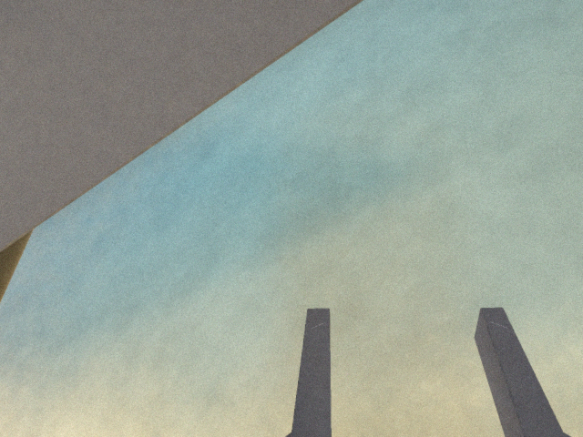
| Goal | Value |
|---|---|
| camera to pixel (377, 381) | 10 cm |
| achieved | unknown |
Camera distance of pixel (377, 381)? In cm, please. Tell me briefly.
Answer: The depth is 46.3 centimeters.
